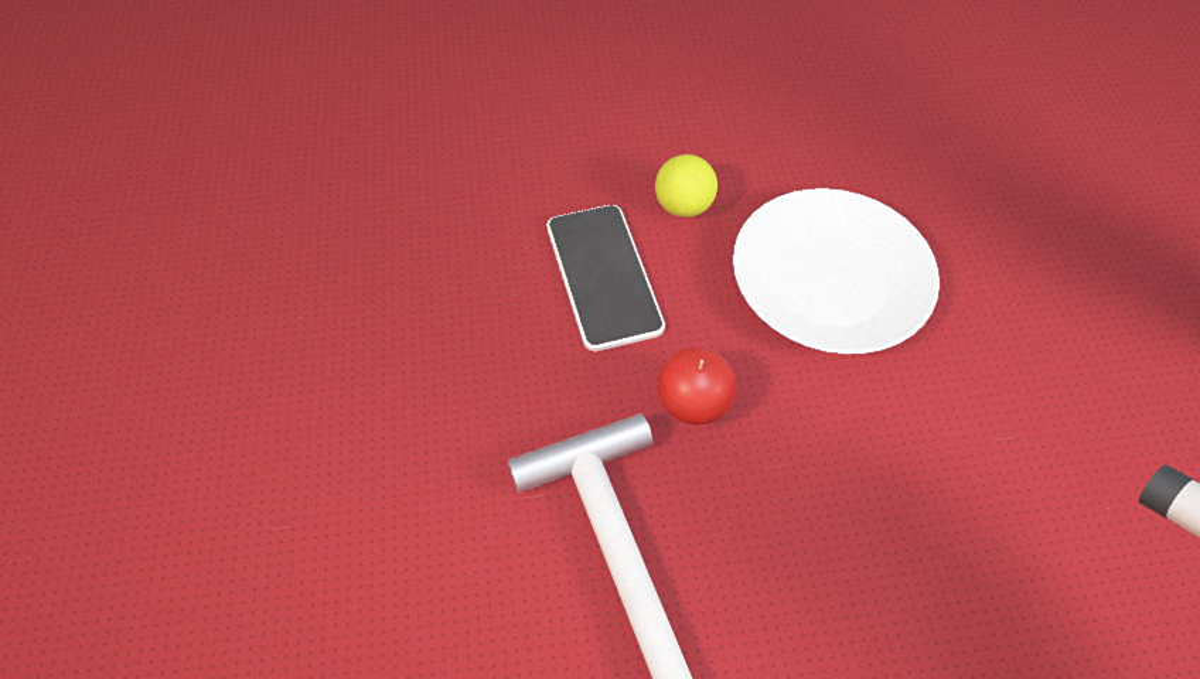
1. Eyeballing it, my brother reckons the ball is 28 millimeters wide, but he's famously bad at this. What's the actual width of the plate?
176 millimeters wide.
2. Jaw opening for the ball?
About 54 millimeters.
